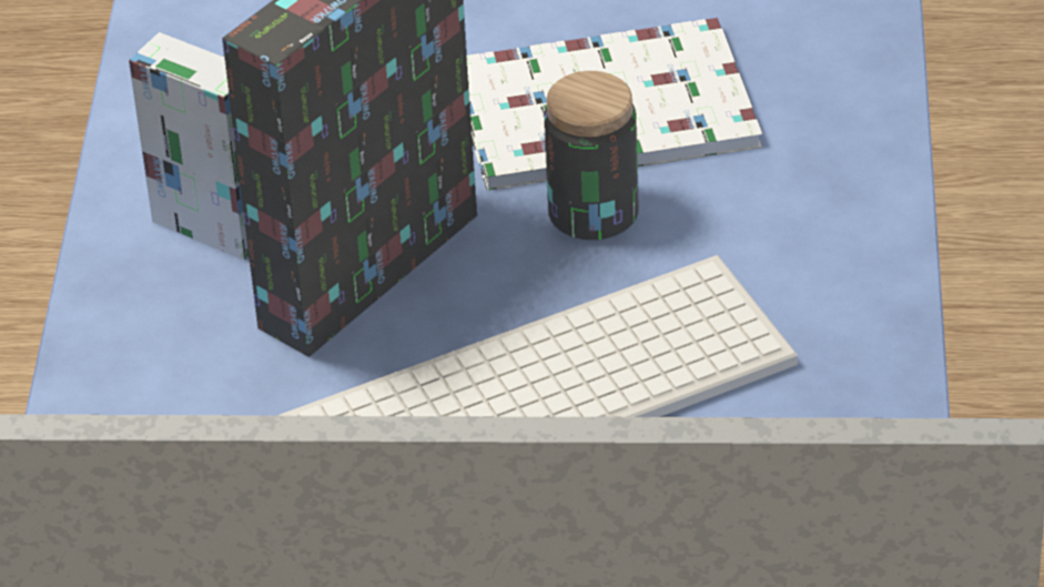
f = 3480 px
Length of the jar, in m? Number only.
0.14
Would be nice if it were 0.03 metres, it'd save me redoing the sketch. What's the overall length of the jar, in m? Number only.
0.14
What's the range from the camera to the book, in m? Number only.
2.94
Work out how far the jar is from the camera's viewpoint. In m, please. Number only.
2.74
